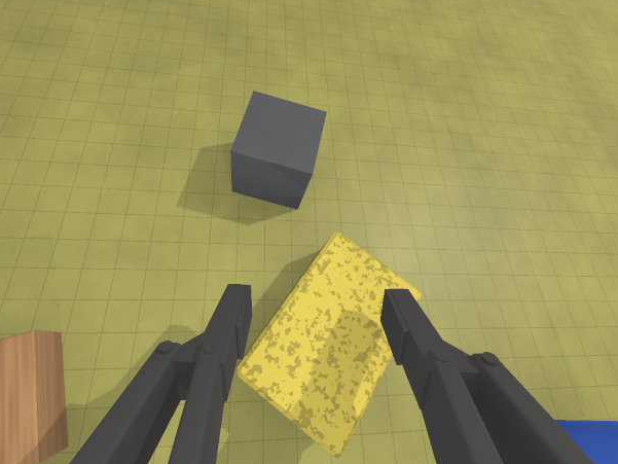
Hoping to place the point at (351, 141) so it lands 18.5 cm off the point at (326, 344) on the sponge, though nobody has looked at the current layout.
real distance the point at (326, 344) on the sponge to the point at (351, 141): 15.5 cm.
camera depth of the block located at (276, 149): 16.6 cm.
